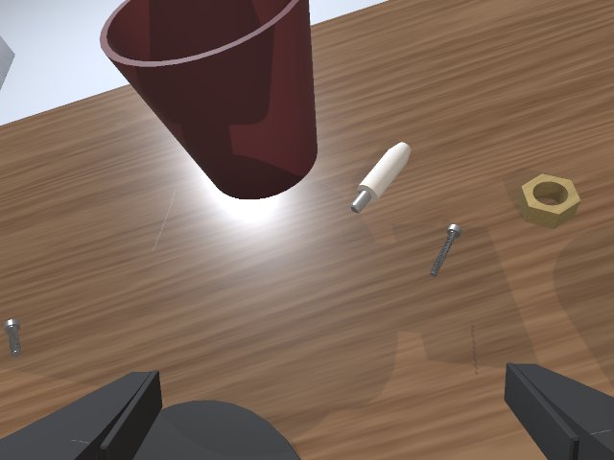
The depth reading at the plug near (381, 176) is 206 mm.
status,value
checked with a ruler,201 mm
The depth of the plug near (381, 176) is 201 mm.
